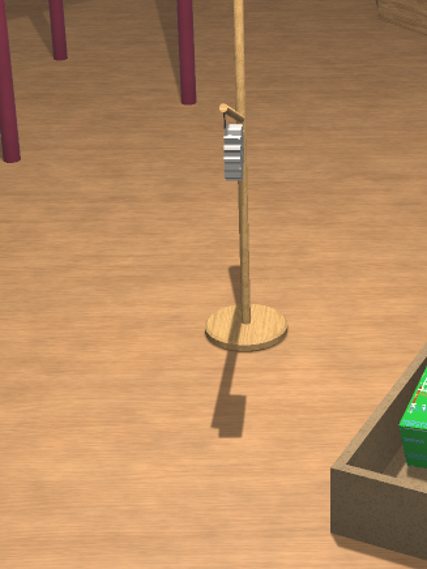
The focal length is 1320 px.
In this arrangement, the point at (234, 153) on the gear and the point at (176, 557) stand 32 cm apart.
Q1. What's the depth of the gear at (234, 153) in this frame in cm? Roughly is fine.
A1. Approximately 106 cm

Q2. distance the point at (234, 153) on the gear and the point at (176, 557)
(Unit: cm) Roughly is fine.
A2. 32 cm

